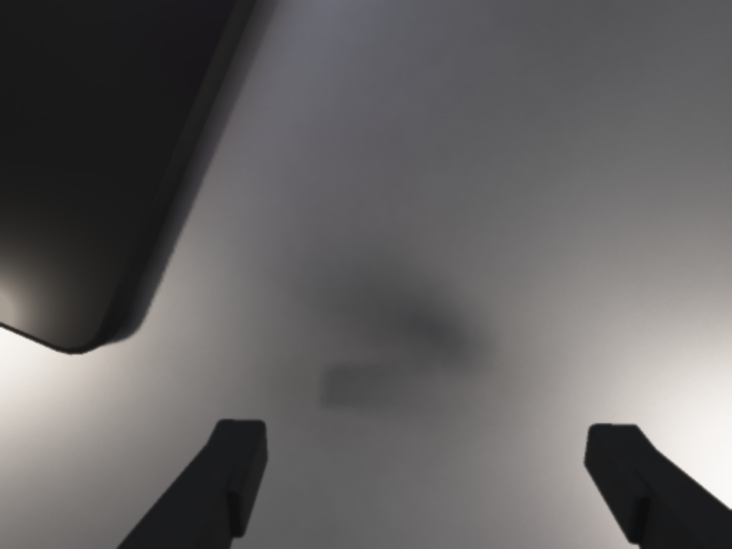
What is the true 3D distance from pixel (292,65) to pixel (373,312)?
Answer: around 6.1 cm
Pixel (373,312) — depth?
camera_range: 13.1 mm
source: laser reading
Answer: 13.1 mm can't be right. It looks like about 13.1 cm.
